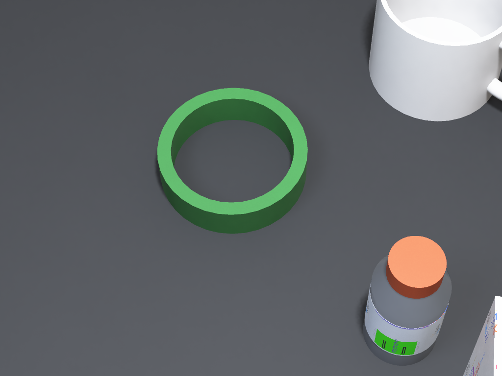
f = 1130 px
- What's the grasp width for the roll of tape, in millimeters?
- 91 mm
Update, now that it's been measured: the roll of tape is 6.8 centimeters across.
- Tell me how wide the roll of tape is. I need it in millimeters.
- 68 mm
